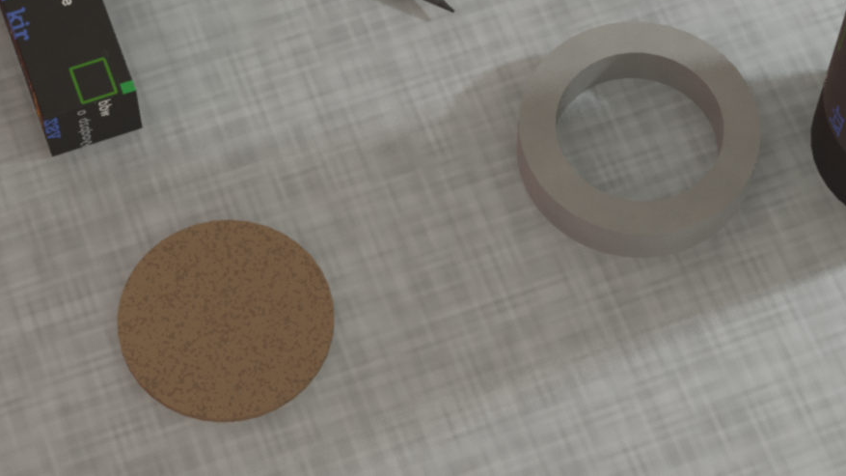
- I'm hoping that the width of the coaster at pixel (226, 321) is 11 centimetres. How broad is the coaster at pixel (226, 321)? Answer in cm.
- Approx. 10 centimetres.
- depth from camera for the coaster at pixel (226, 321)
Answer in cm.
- Approx. 115 centimetres.
